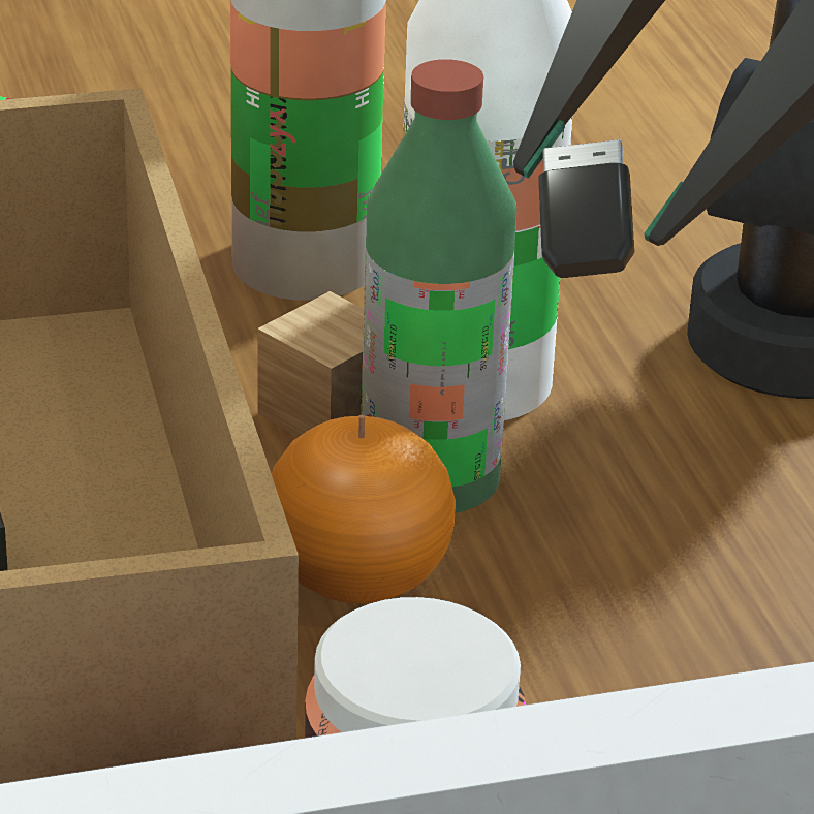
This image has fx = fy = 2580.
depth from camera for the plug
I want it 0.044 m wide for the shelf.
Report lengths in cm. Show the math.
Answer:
Physical size ≈ 3.1 cm
Edges: (540, 211), (632, 206)
Size in the image = sqrt((632 - 540)^2 + (211 - 206)^2) = 92 px
Distance from the camera = focal length * physical size / size in the image = 2580 * 3.1 / 92 = 86.9 cm
